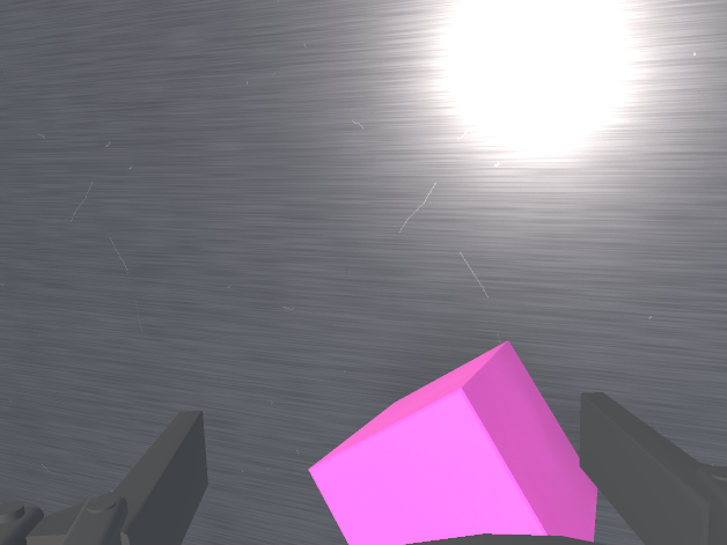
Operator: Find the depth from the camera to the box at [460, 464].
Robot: 20.6 centimetres
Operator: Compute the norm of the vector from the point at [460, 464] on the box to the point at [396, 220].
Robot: 13.8 centimetres
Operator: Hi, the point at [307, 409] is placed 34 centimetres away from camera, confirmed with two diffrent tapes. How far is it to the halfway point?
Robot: 17 centimetres
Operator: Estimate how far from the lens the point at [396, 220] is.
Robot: 31.5 centimetres
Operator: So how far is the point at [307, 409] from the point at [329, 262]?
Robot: 8 centimetres
